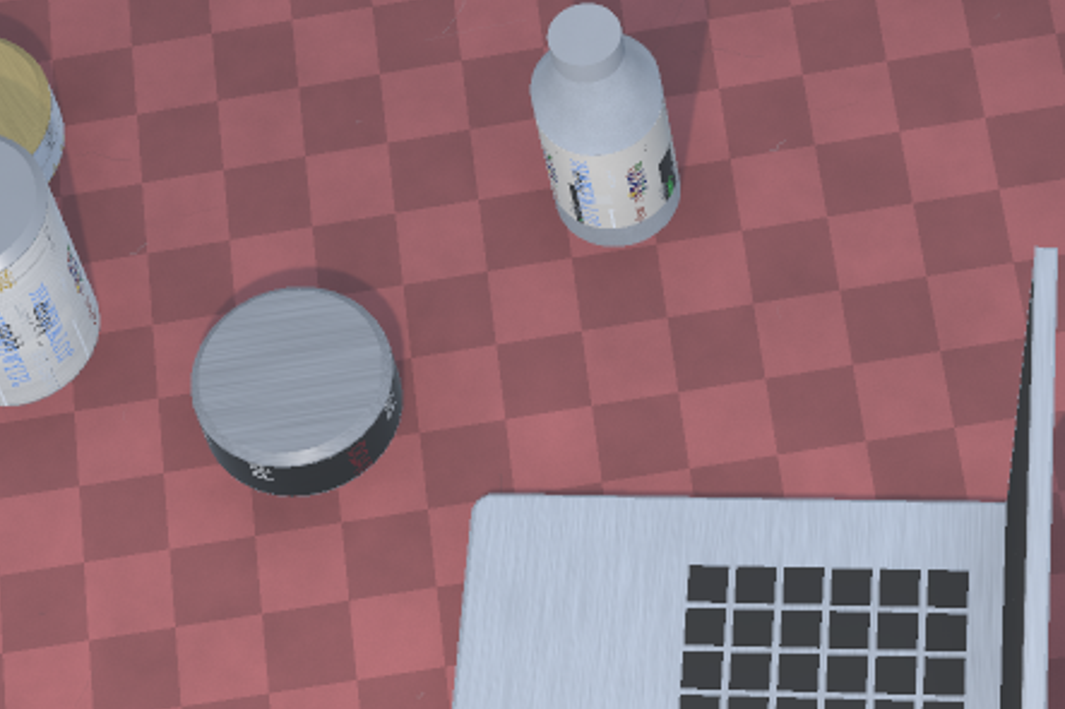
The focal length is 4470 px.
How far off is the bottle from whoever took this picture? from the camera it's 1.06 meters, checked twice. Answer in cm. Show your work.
Depth: about 106.0 cm (as stated)
No estimate is needed, so the answer is 106.0 cm.
